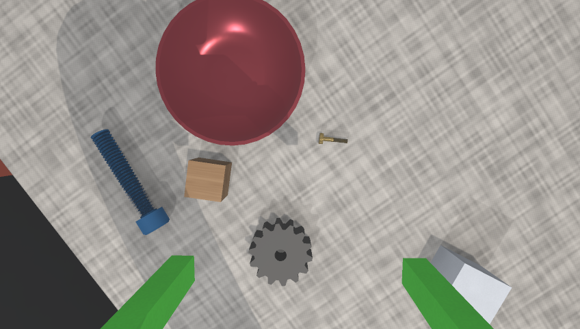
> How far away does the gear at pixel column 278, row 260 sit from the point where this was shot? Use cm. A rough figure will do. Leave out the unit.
29
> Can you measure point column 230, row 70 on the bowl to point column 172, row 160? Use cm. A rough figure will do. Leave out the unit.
10
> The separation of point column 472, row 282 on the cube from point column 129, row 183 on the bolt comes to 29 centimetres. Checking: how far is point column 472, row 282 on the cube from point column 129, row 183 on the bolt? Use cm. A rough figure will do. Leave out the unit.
29
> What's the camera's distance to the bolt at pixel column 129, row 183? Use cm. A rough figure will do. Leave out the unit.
28
